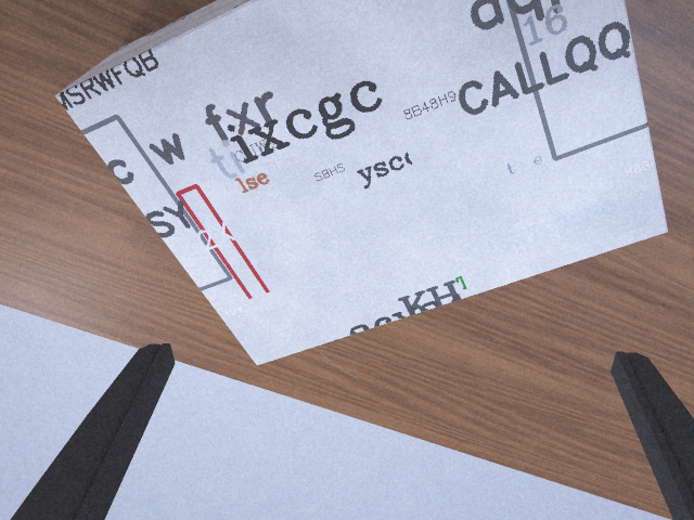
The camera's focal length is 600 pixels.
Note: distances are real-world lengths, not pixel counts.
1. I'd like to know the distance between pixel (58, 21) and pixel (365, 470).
1.408m
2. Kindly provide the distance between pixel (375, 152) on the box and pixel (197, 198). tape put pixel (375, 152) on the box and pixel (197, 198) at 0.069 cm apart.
Roughly 0.069m. The 0.069 cm figure must have the wrong number or unit.
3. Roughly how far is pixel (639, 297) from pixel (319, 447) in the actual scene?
1.244m
